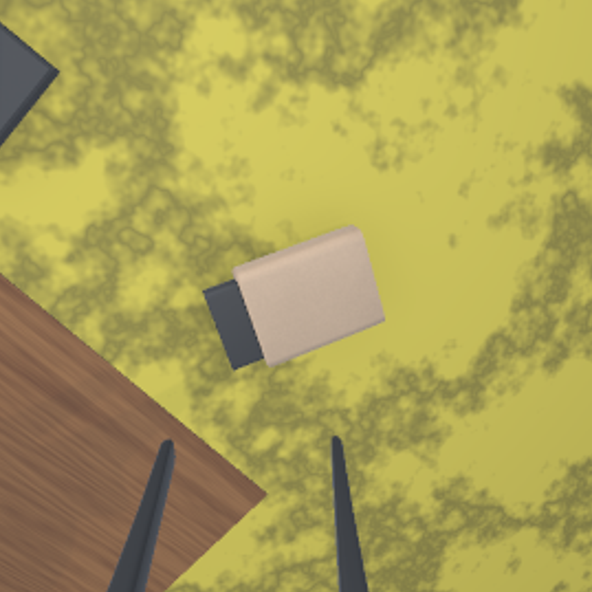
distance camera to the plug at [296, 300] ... 7 inches
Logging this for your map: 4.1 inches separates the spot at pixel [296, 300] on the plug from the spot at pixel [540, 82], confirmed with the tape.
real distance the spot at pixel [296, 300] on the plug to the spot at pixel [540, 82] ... 4.1 inches
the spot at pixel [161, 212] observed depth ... 7.1 inches
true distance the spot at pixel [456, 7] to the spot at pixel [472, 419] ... 5.5 inches
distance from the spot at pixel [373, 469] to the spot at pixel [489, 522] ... 2.4 inches
